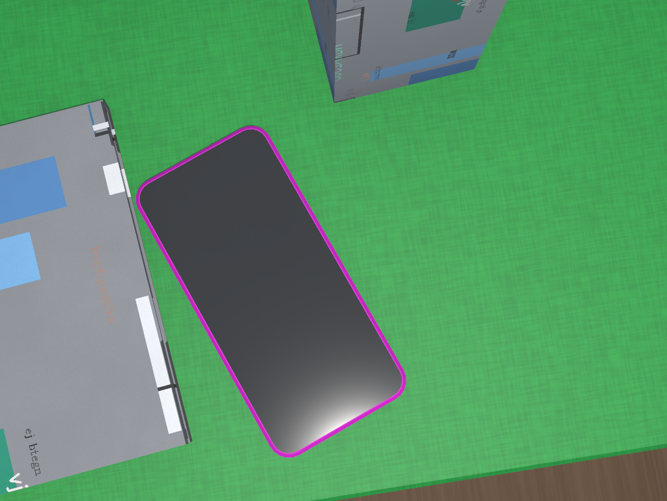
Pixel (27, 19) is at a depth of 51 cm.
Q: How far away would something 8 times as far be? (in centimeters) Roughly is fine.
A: Going by the figure you gave, it's 408 cm.
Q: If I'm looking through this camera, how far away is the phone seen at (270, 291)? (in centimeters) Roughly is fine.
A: It's 49 cm away.
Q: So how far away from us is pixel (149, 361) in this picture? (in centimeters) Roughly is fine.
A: The depth is 48 cm.
